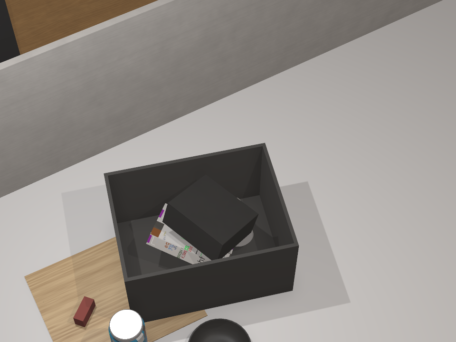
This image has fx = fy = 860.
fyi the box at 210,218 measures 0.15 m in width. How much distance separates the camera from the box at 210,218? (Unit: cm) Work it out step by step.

Physical span ≈ 15.0 cm (given)
Endpoints: (179, 193), (240, 241)
Span in the image = √((240 - 179)² + (241 - 193)²) = 78 px
Distance from the camera = focal length · physical span / span in the image = 860 · 15.0 / 78 = 165.4 cm
